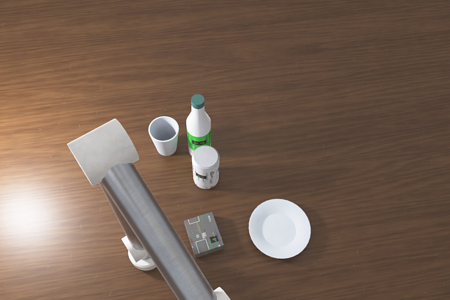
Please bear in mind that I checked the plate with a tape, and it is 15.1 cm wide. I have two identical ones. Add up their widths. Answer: 30.2 cm
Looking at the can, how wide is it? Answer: 6.2 cm
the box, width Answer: 7.3 cm
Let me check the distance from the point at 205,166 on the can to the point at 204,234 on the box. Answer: 16.5 cm
